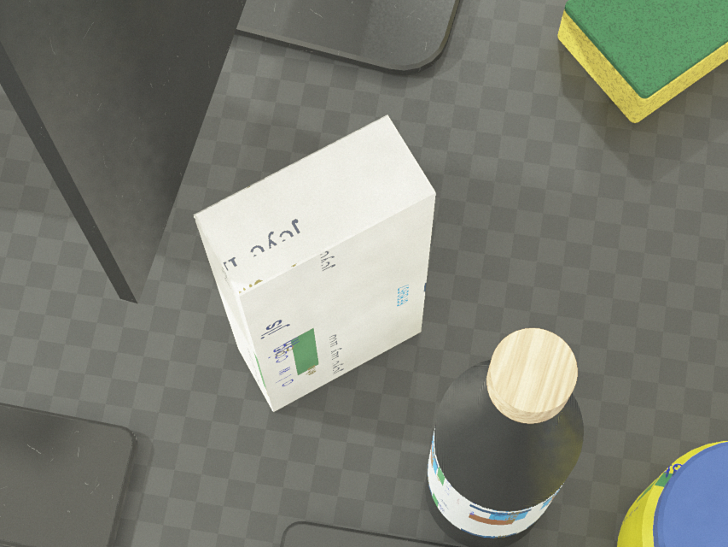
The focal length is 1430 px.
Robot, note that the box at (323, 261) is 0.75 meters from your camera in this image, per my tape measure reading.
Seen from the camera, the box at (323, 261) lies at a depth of 0.75 meters.
